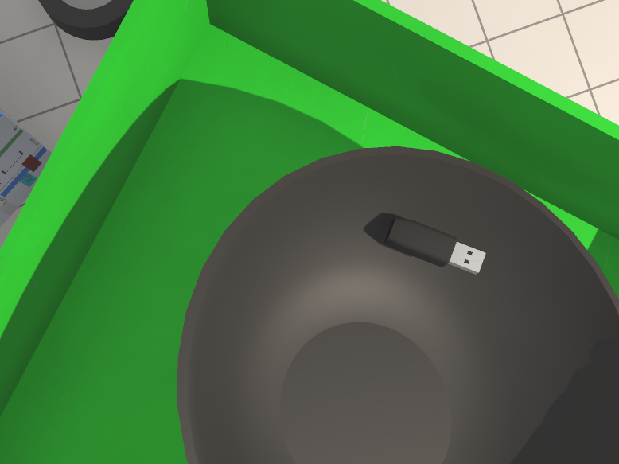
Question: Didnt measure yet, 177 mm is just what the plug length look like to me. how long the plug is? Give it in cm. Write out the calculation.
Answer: Distance ≈ 37.2 cm
Edges: (389, 228), (481, 264)
Size in the image = sqrt((481 - 389)^2 + (264 - 228)^2) = 99 px
Focal length ≈ 1000 px
Real size = distance * size in the image / focal length = 37.2 * 99 / 1000 = 3.7 cm
